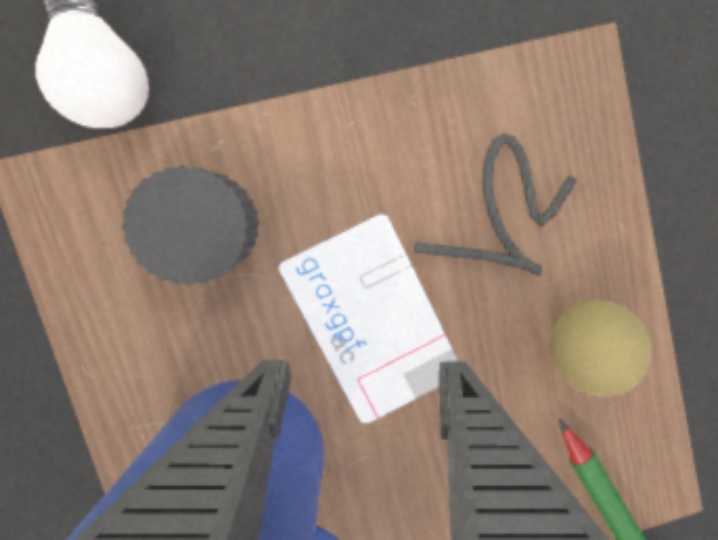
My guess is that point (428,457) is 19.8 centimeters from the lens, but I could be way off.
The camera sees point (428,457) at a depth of 23.9 centimeters.
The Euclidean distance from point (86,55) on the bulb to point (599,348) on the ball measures 22.1 centimeters.
